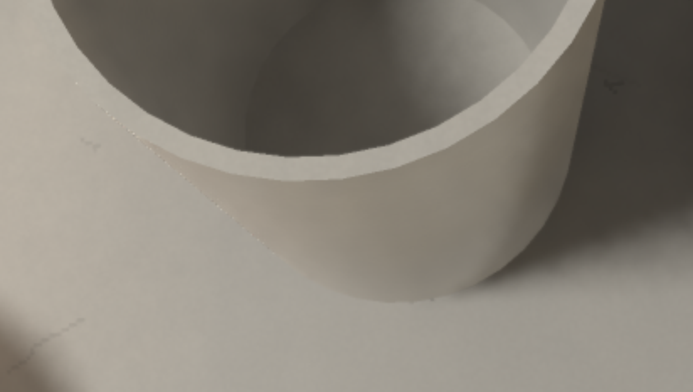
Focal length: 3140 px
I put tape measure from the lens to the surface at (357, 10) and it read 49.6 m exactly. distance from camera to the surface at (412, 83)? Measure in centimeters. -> Depth: 49.2 cm.
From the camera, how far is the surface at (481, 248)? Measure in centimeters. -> 45.9 cm from the camera.
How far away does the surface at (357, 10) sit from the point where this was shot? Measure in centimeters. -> I think there's been a mix-up: it looks like 49.6 cm, not 49.6 m.
